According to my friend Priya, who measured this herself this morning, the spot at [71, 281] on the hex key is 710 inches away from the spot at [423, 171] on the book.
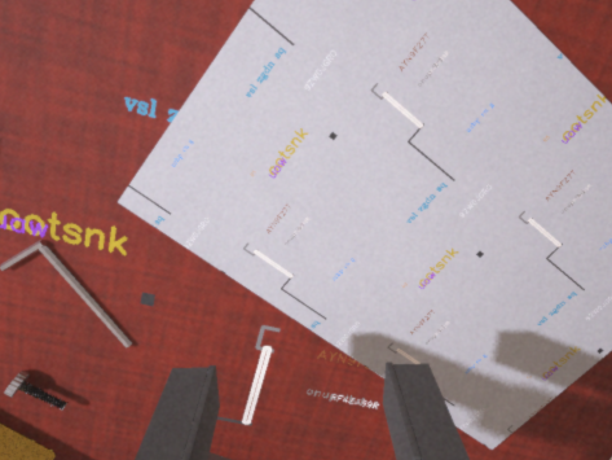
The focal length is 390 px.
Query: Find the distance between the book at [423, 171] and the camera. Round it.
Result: 7 inches
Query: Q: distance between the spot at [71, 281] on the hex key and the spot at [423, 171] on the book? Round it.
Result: About 7 inches, going by the photo. Is 710 inches a typo?
